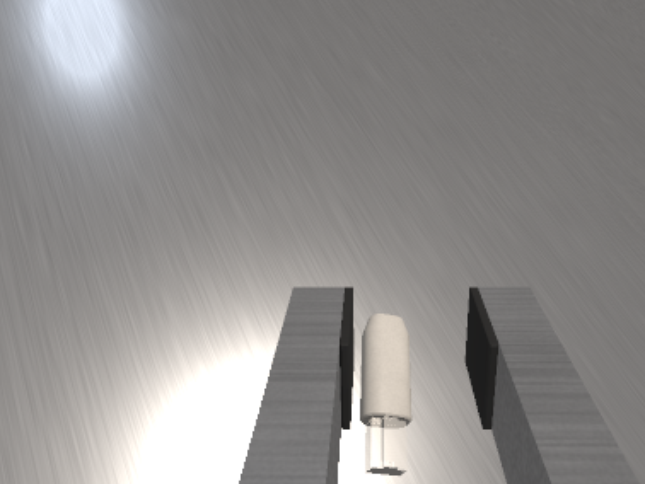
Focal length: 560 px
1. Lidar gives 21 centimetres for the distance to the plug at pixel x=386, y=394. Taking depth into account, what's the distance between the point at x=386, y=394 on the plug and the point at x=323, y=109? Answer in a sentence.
It comes to 16.5 centimetres.
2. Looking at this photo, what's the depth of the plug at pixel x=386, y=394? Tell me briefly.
From what you told me, 21 centimetres.
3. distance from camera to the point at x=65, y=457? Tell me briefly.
19.1 centimetres from the camera.
